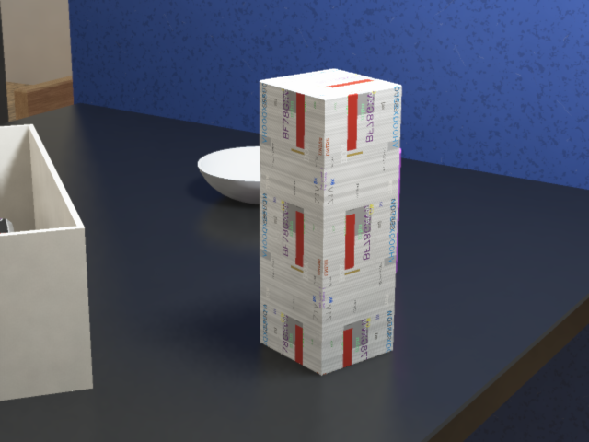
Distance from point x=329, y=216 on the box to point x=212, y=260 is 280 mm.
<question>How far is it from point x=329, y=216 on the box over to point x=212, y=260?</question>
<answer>280 mm</answer>
